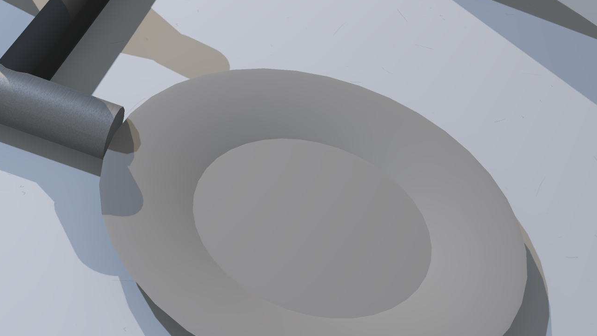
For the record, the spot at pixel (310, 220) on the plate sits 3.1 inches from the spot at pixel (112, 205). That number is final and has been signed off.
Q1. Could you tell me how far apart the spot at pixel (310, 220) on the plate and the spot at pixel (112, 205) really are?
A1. 3.1 inches

